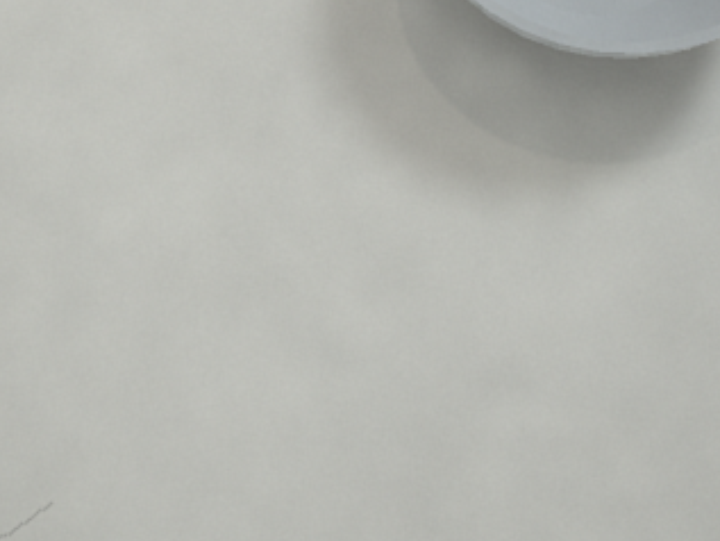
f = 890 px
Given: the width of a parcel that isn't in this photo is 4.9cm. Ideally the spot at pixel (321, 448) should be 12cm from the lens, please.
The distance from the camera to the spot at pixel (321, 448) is 24cm.
